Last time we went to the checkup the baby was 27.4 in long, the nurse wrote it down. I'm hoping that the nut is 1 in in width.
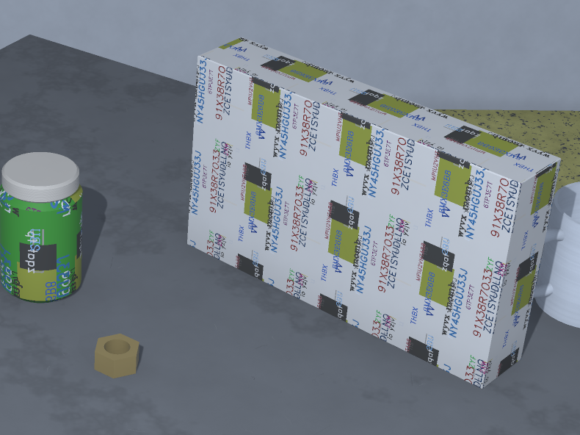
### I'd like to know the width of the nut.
roughly 1.3 in

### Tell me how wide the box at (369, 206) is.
roughly 7.3 in

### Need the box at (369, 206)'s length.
roughly 12 in

